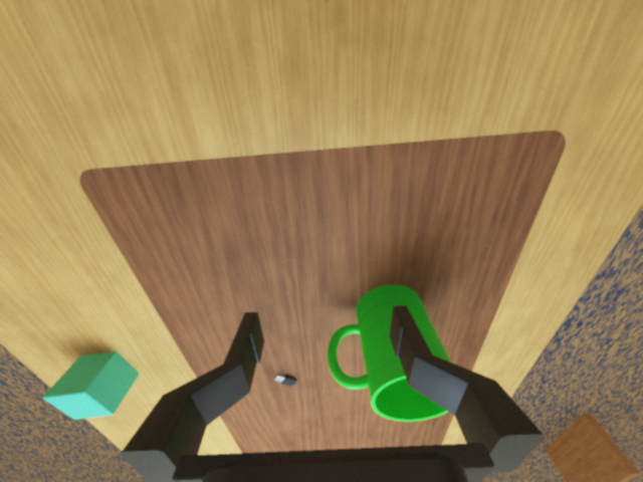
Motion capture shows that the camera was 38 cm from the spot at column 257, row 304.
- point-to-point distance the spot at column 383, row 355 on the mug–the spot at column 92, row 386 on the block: 46 cm.
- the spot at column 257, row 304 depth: 38 cm.
